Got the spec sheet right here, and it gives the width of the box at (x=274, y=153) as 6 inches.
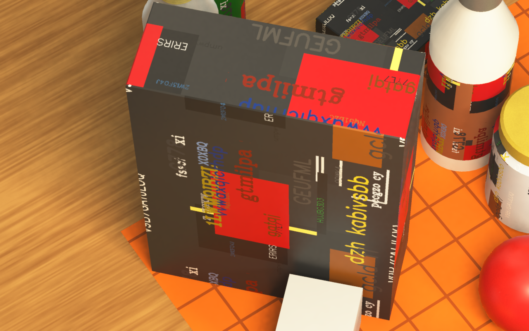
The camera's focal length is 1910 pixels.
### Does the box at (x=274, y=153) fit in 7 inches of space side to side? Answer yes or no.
yes

